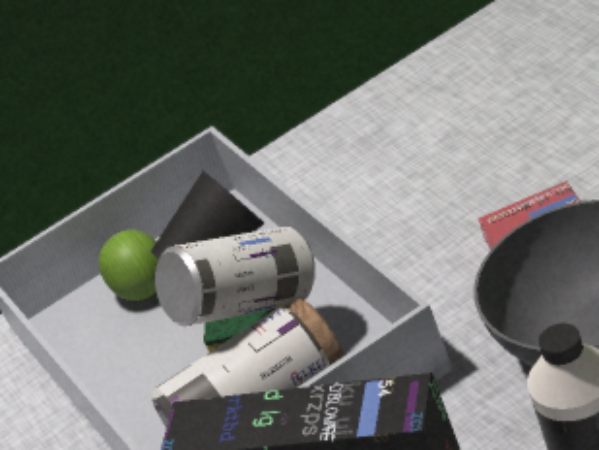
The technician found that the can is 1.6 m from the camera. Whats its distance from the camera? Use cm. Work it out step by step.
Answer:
Distance = 160.0 cm, as given
So the depth is 160.0 cm.
